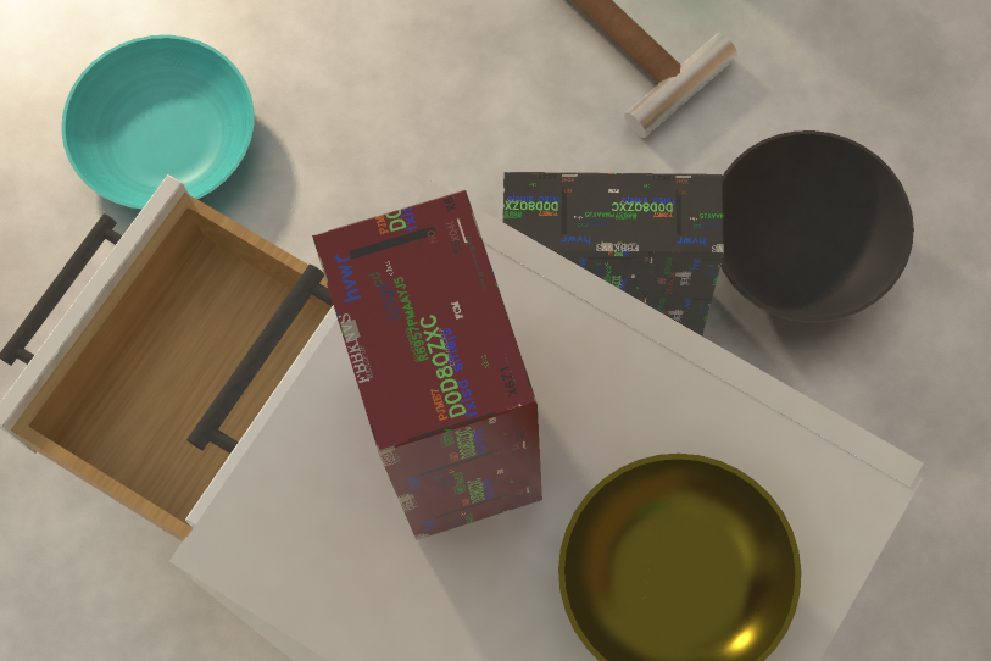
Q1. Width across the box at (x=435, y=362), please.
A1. 0.067 meters

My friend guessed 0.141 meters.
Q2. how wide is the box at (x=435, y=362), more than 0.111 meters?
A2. No

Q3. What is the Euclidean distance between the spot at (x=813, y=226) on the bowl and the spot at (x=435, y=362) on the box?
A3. 0.746 meters

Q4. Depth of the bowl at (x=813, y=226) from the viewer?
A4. 1.343 meters

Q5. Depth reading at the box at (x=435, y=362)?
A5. 0.658 meters

